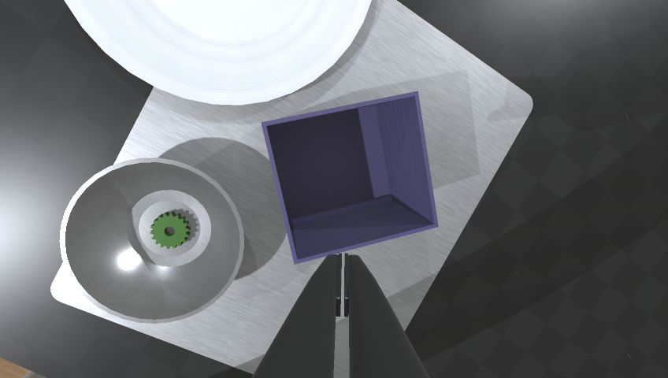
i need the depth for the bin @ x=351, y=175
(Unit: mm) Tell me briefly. 309 millimeters, roughly.
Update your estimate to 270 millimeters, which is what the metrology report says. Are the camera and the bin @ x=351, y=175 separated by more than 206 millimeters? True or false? true
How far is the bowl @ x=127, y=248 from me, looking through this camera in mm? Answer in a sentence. The depth is 246 millimeters.
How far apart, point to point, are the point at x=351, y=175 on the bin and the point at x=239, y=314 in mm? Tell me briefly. 133 millimeters
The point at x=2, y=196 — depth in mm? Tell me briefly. 233 millimeters.
